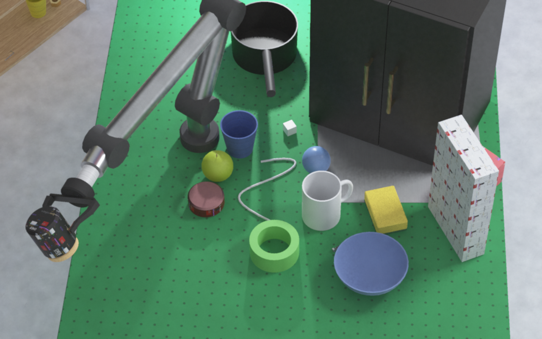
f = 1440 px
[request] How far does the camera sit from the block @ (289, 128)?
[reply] 3.47 m
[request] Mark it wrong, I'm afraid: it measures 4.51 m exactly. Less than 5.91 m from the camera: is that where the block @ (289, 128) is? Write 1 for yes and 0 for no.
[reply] 1
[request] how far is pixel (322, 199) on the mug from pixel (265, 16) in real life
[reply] 0.76 m
